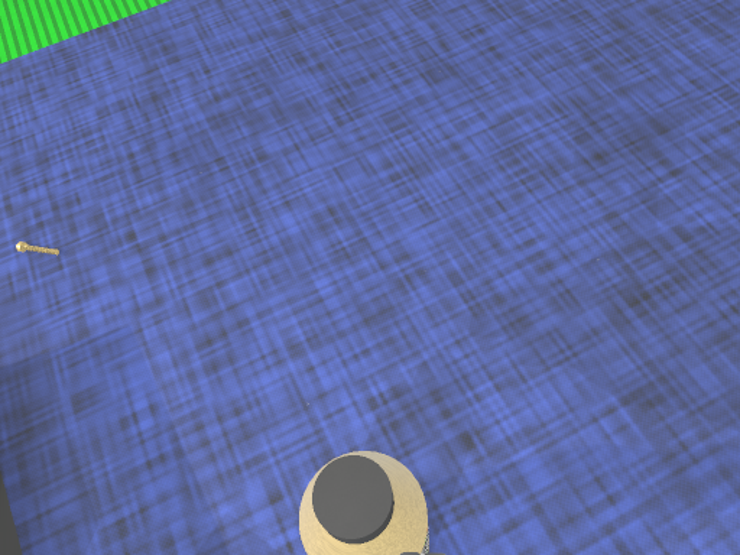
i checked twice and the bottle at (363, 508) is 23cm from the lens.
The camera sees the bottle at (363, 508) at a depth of 23cm.
